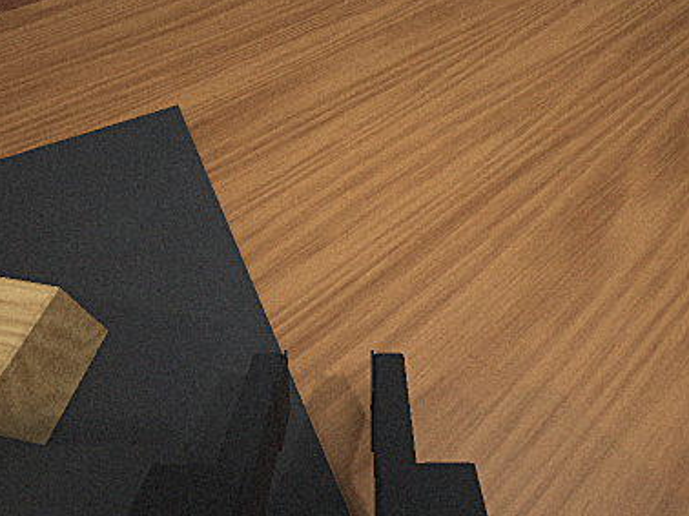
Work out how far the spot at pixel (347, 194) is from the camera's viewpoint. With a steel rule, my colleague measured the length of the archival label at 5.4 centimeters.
21.1 centimeters
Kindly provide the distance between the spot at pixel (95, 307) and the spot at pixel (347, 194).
11 centimeters
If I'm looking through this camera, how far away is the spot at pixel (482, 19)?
28.2 centimeters
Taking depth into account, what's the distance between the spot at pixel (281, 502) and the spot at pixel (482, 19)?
28.7 centimeters
